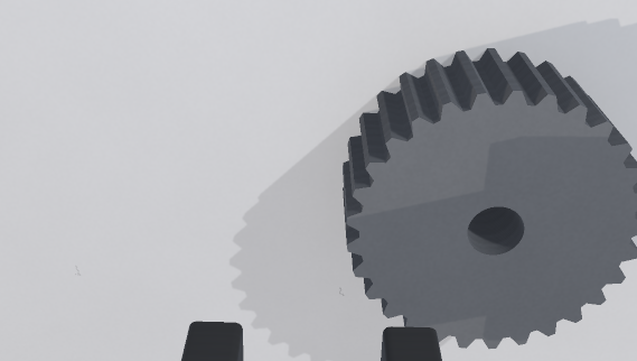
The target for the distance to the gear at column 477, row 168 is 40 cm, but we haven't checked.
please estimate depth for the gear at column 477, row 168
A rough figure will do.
approx. 13 cm
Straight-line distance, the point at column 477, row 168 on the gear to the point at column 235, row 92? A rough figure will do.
approx. 5 cm
